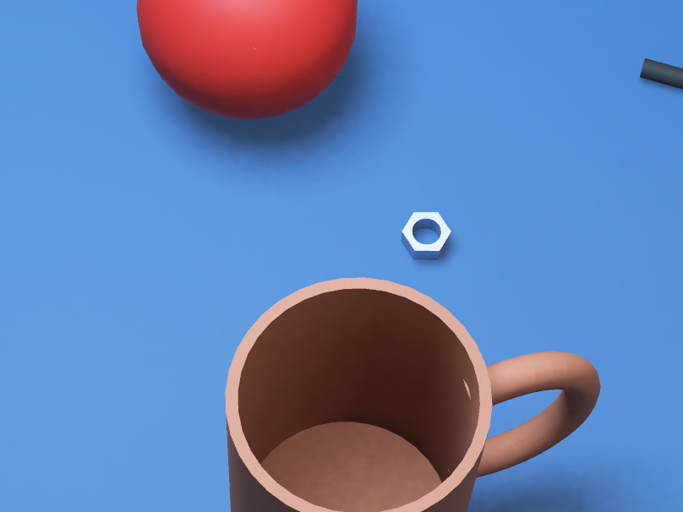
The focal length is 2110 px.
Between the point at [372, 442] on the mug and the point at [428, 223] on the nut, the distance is 7.3cm.
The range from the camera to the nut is 64.2cm.
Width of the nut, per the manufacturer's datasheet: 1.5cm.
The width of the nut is 1.5cm.
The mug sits 63.2cm from the camera.
